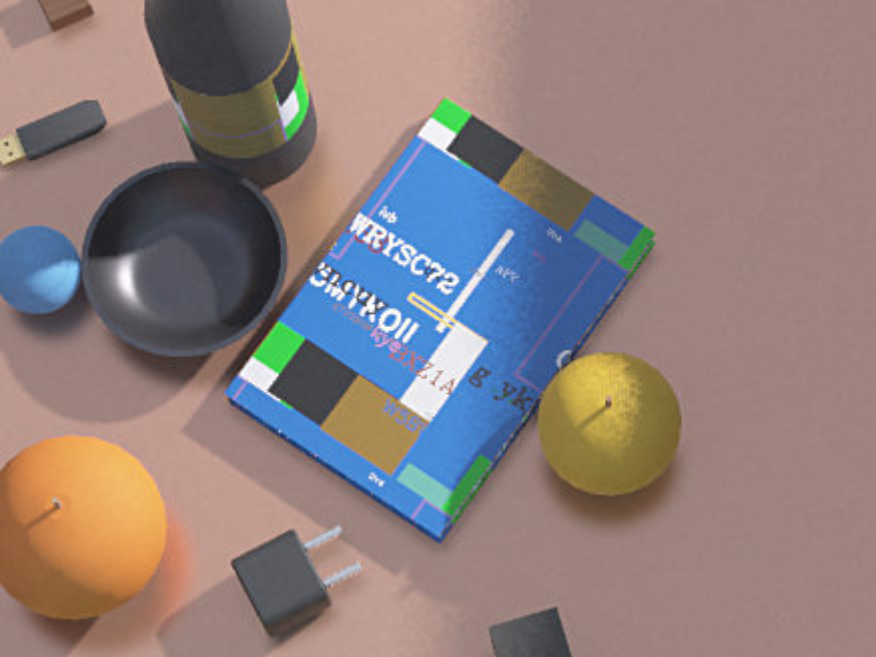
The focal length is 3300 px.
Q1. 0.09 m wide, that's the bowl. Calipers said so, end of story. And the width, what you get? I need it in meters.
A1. 0.09 m

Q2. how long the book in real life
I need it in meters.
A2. 0.17 m end to end.

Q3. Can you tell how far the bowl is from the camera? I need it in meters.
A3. It's 1.47 m away.

